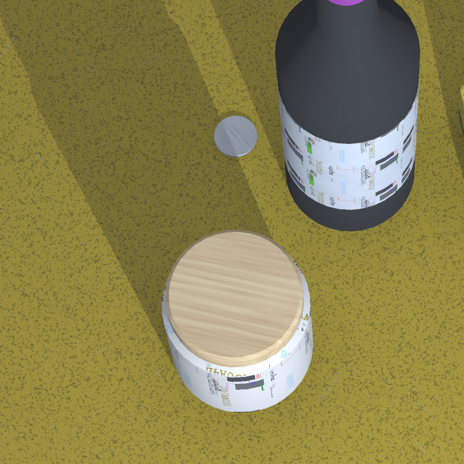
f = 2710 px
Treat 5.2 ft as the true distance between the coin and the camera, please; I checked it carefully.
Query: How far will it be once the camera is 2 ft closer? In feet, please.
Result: 3.2 ft
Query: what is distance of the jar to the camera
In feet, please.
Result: 4.7 ft
